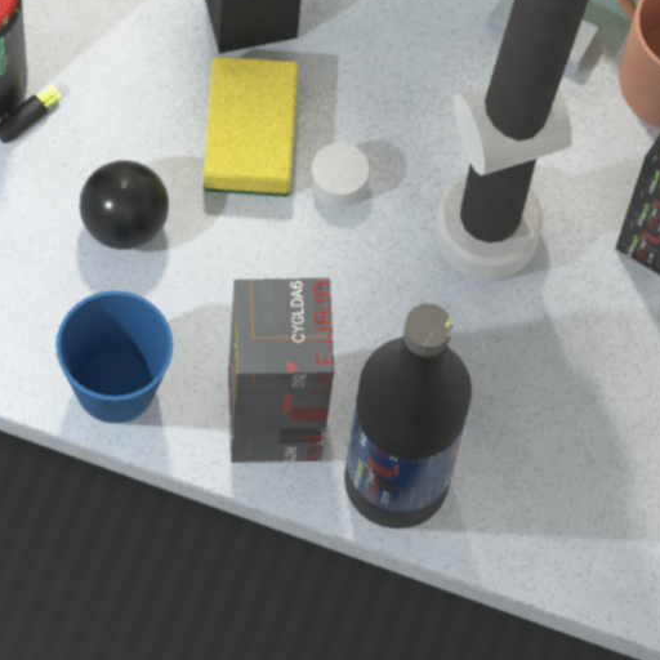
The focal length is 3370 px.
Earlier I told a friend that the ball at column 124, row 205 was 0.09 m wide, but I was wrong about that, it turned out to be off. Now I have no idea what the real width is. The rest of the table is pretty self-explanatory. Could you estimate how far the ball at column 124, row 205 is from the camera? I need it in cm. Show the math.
True span ≈ 6.5 cm
Opposite edges: (79, 204), (168, 204)
Apparent span = 168 − 79 = 89 px
Depth = focal length × true span / apparent span = 3370 × 6.5 / 89 = 246.1 cm
